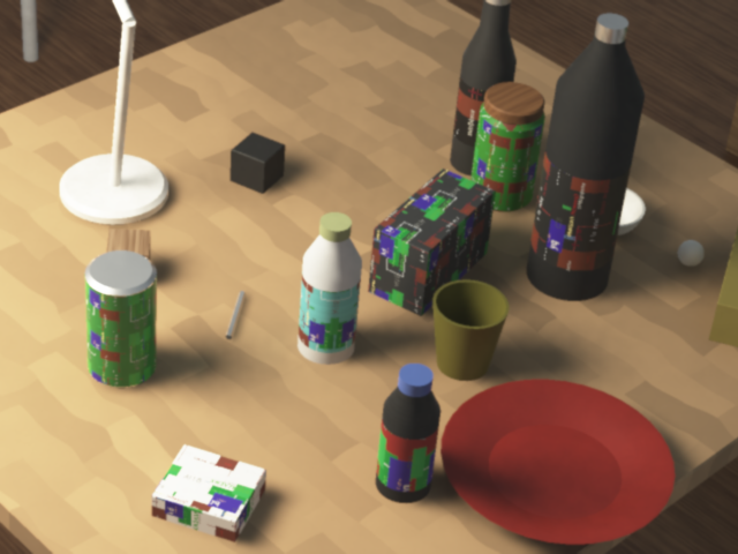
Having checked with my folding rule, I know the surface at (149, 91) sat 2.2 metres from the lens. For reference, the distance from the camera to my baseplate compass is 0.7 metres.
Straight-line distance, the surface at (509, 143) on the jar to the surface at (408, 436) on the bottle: 0.5 metres.
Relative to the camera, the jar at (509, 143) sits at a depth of 2 metres.
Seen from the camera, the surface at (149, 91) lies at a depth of 2.2 metres.
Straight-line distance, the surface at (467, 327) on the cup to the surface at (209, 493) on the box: 0.3 metres.
